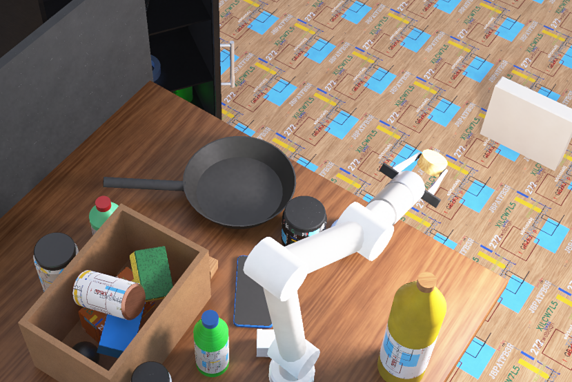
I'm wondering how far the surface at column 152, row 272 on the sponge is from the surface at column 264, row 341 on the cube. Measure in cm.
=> 25
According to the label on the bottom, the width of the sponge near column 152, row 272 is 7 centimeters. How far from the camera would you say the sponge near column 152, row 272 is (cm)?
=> 178
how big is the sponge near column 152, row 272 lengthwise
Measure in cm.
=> 10
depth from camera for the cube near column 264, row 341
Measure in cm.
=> 183
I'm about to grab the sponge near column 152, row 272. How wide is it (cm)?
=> 7
